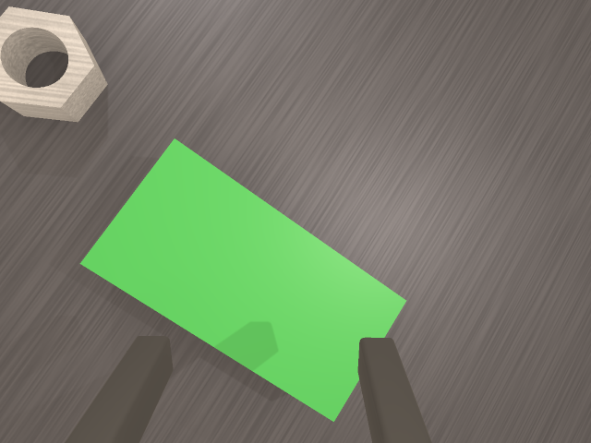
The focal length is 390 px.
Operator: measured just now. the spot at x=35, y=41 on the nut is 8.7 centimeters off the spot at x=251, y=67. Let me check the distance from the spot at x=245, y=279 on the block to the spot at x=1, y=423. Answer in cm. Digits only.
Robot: 11.7
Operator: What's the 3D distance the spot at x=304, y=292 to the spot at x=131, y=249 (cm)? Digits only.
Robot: 6.2
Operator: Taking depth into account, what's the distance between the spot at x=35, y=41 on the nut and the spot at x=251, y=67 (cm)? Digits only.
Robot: 8.7
